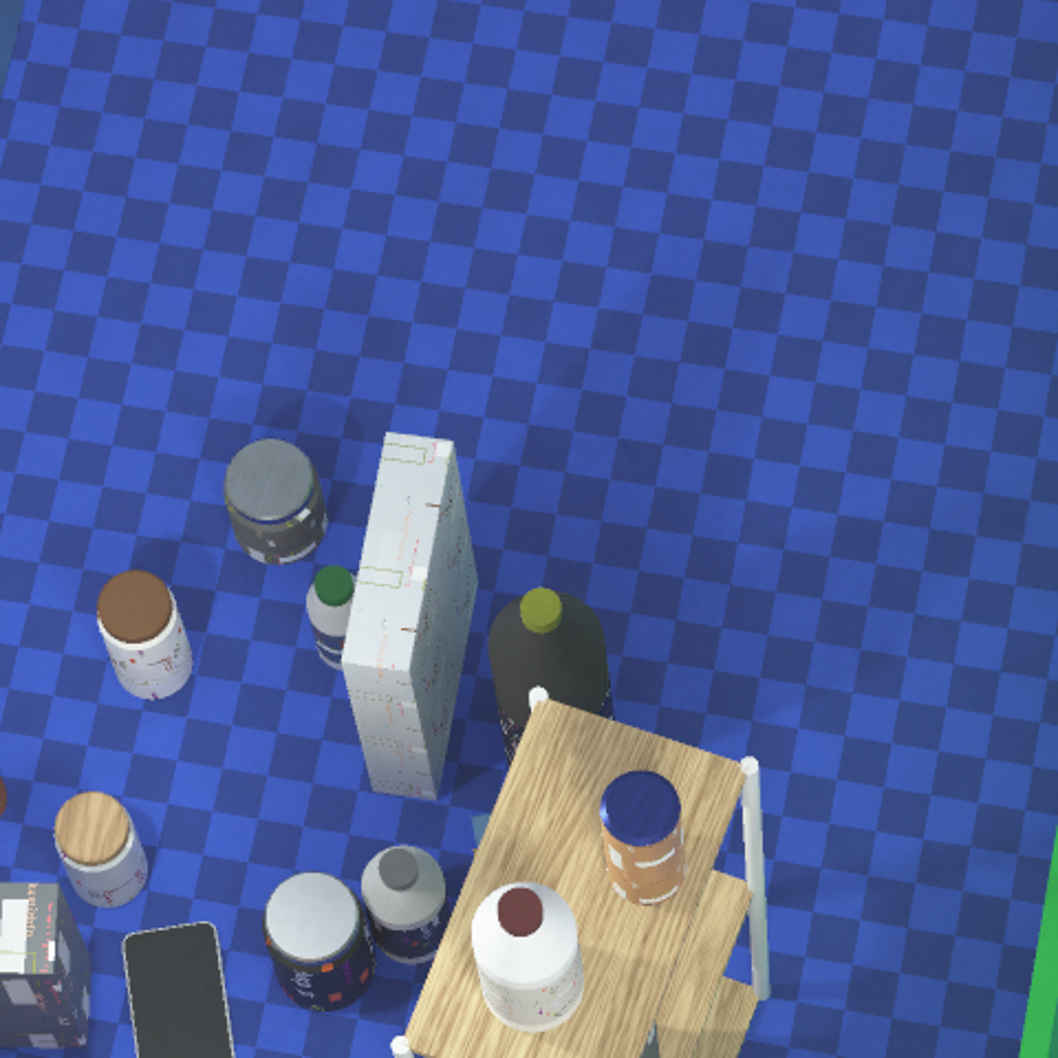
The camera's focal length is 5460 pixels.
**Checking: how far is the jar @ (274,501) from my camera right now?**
~4.32 m

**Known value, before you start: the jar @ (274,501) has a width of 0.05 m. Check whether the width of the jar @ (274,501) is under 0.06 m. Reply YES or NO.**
YES

